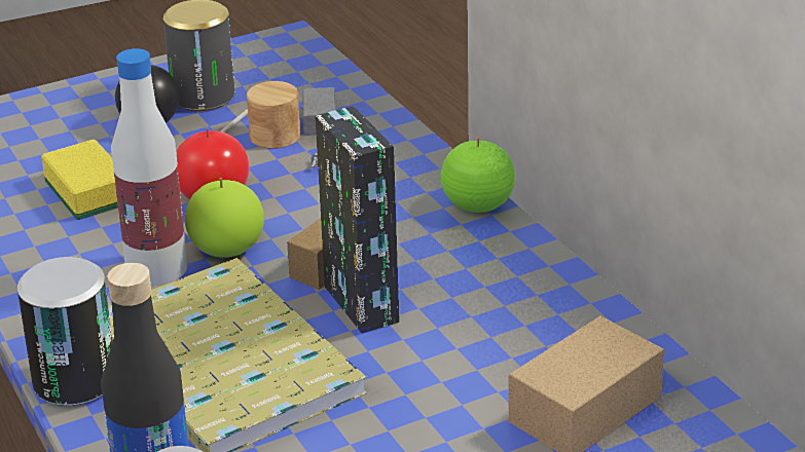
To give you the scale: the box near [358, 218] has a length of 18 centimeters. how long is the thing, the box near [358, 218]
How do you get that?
Real size = 18.0 cm (from the question)
No estimate is needed, so the answer is 18.0 cm.
